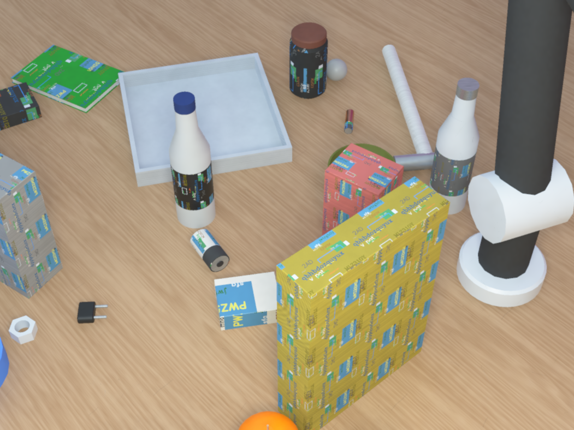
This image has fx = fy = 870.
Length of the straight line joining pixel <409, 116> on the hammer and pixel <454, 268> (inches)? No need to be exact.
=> About 13 inches.
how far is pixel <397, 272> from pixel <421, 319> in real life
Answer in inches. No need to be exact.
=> They're about 6 inches apart.
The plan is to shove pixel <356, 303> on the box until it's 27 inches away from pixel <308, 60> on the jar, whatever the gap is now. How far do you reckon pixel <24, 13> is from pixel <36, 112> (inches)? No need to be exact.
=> Just about 13 inches.
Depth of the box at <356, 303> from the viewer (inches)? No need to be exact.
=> Somewhere near 38 inches.
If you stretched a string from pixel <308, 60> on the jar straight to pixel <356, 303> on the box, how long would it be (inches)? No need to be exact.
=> Just about 25 inches.
